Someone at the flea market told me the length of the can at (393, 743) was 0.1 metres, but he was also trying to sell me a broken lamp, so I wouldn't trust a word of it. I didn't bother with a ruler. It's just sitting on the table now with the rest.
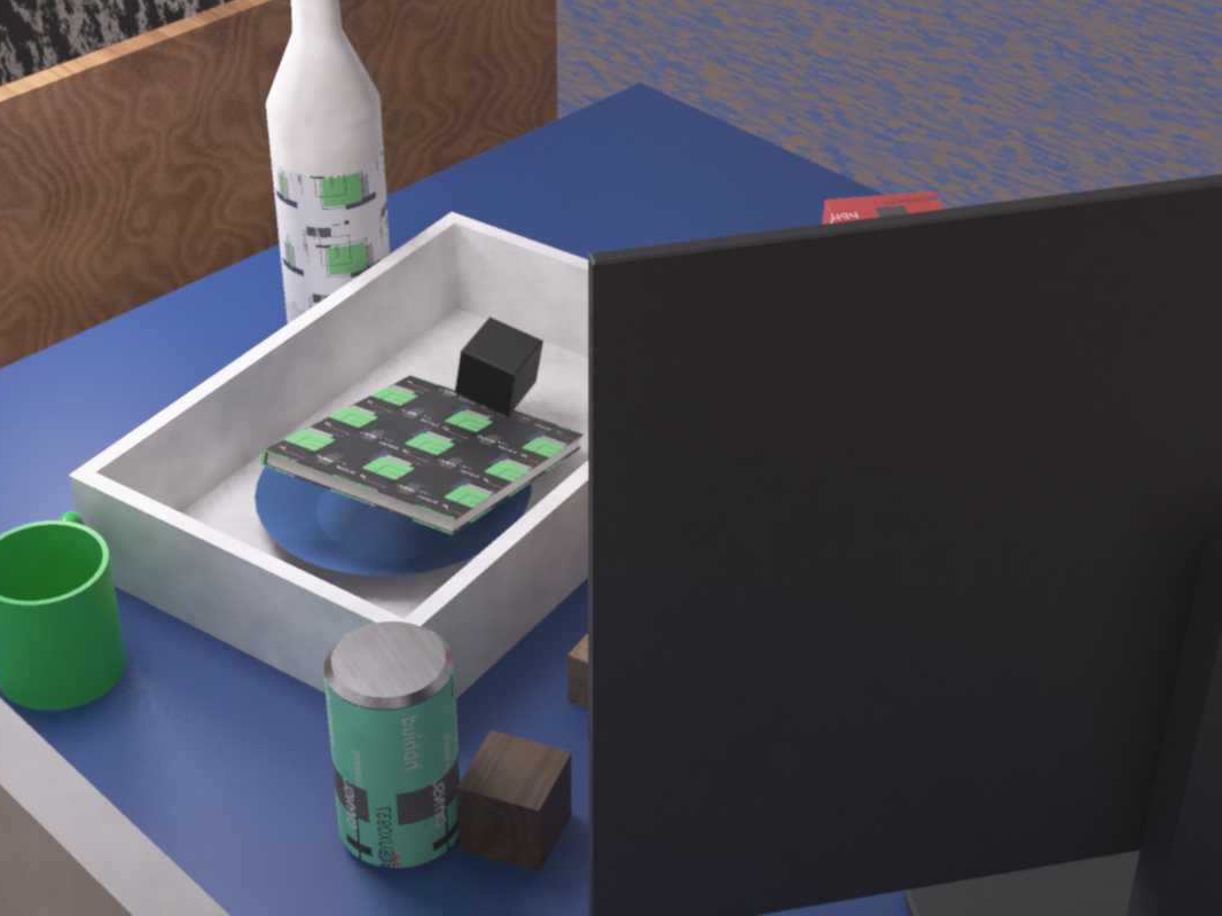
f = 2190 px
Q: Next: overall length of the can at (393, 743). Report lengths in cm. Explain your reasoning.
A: Distance ≈ 113.4 cm
Opposite edges: (385, 621), (404, 868)
Size in pixels = √((404 - 385)² + (868 - 621)²) = 248 px
Physical size = distance × size in pixels / focal length = 113.4 × 248 / 2190 = 12.8 cm
